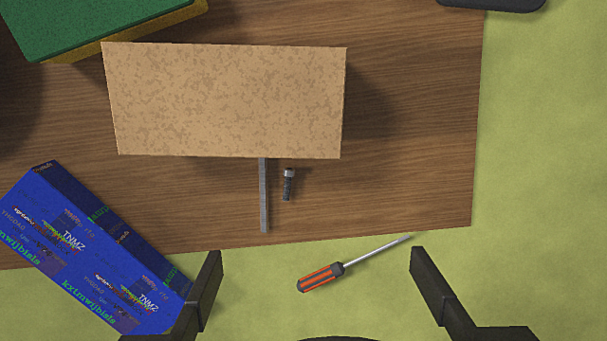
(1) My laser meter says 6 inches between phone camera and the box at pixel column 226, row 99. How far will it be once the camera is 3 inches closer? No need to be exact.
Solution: 3 inches.
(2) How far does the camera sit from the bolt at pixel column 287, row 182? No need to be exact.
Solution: 8 inches.
